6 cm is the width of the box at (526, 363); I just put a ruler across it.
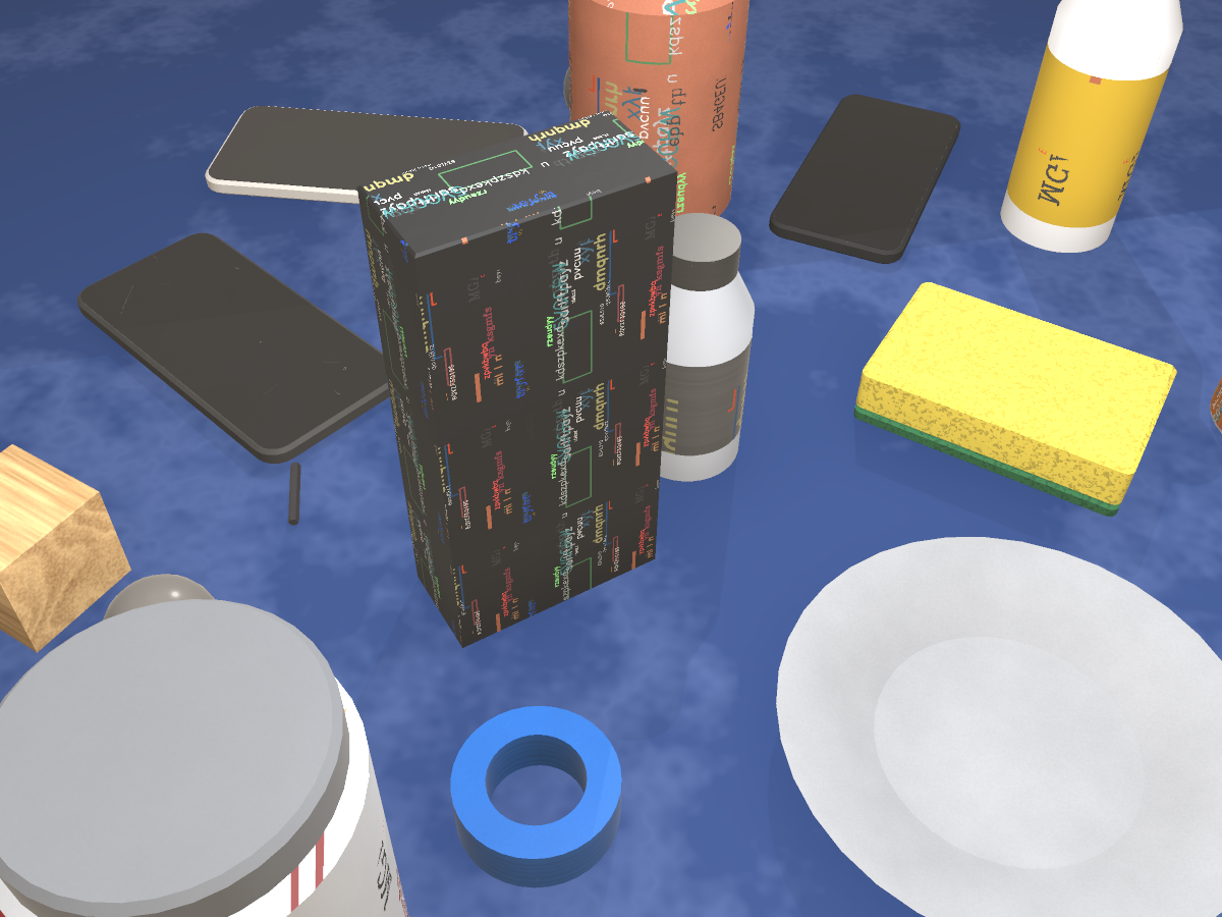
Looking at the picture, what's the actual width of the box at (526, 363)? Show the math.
True size = 6.0 cm (as stated)
There's nothing to calculate: the width is 6.0 cm.
